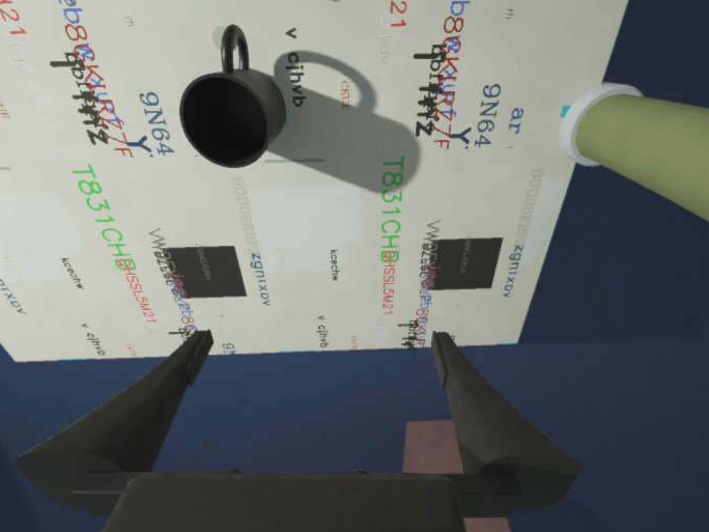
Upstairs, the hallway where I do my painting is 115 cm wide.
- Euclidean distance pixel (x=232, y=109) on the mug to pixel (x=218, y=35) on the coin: 7 cm
